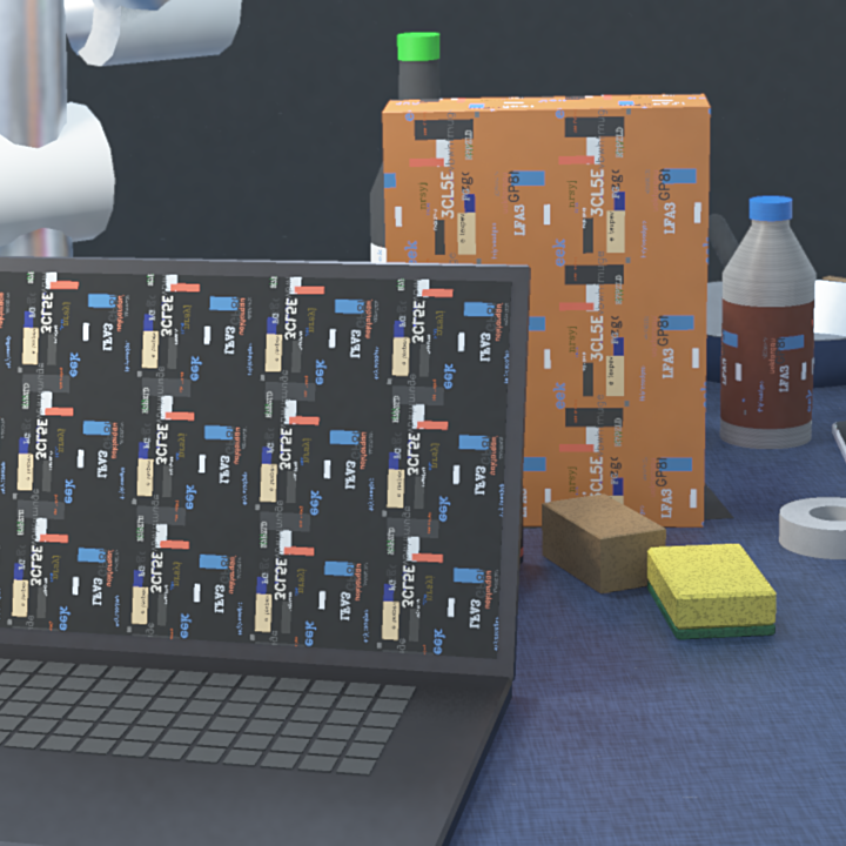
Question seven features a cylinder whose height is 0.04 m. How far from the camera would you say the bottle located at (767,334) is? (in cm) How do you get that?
True size ~ 6.5 cm
Edge pixels: (721, 321), (813, 323)
Apparent size = sqrt((813 - 721)**2 + (323 - 321)**2) = 92 px
Focal length ~ 2200 px
Depth = focal length * true size / apparent size = 2200 * 6.5 / 92 = 155.4 cm
